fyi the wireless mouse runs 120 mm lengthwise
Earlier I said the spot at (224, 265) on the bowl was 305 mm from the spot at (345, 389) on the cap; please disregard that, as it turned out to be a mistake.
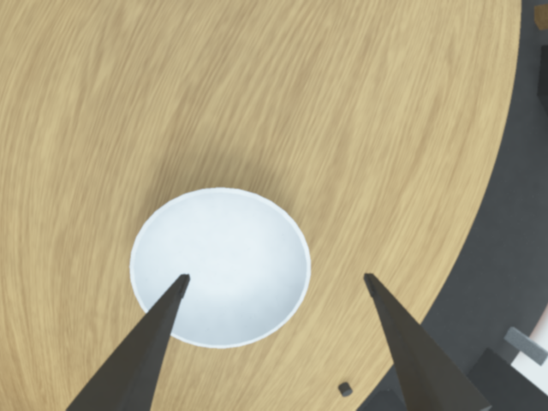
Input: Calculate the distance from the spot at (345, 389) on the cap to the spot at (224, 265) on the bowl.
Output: 250 mm
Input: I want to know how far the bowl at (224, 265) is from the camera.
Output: 225 mm
